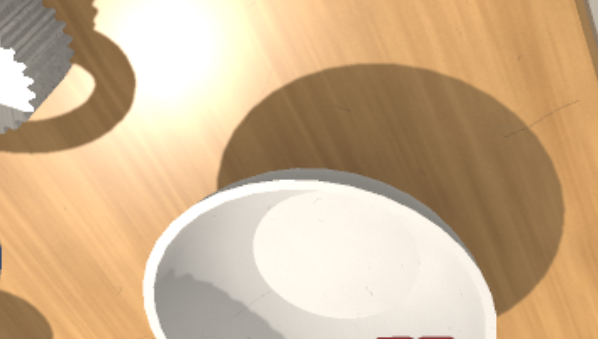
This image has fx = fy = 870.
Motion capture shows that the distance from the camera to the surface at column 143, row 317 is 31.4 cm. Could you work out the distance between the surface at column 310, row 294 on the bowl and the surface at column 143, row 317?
6.4 cm
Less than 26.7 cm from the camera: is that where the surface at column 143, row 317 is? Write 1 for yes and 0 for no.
0
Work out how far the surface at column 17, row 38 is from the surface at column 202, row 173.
6.5 cm
